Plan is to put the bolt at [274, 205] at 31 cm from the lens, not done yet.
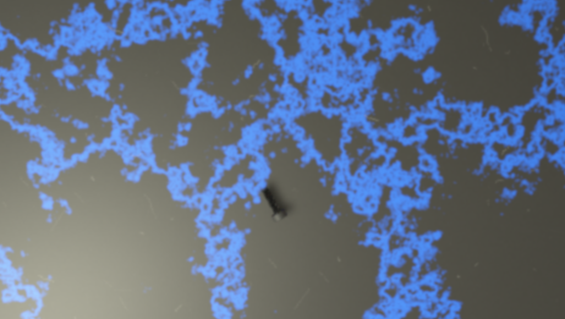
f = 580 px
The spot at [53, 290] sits 36.8 cm from the camera.
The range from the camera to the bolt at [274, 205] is 35.6 cm.
